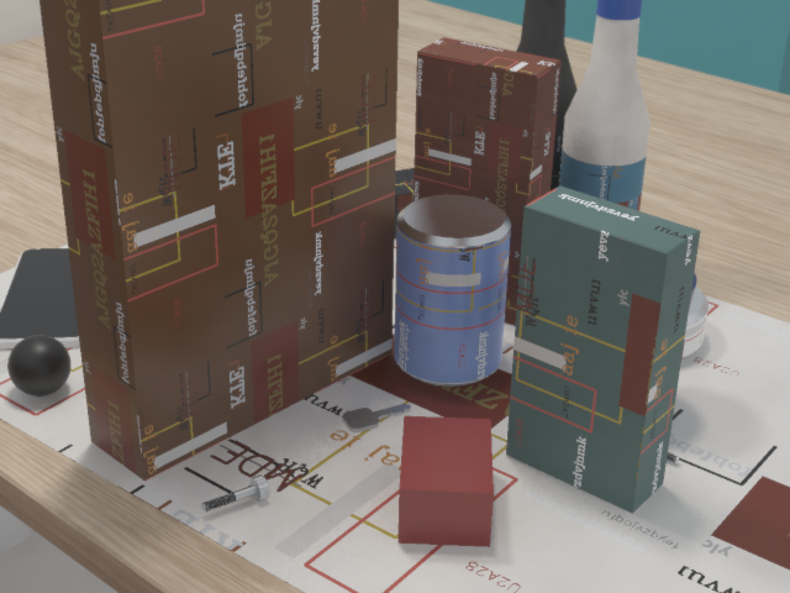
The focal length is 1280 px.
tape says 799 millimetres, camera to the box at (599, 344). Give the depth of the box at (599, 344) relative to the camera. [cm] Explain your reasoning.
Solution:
Depth ≈ 79.9 cm (your figure)
There's nothing to calculate: the depth is 79.9 cm.
